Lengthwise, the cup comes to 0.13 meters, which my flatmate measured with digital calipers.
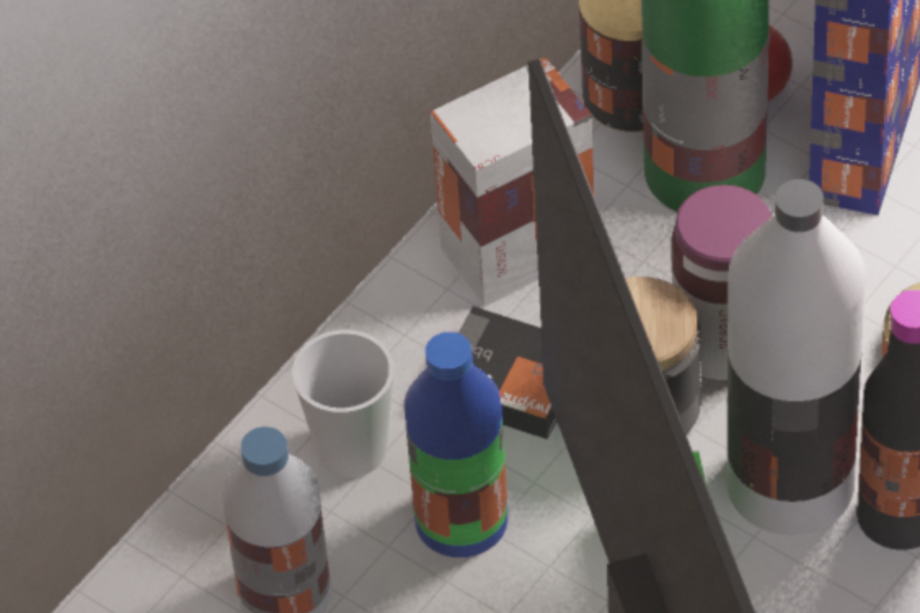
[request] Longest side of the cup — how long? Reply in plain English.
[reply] The longest visible dimension of the cup is 0.13 meters.
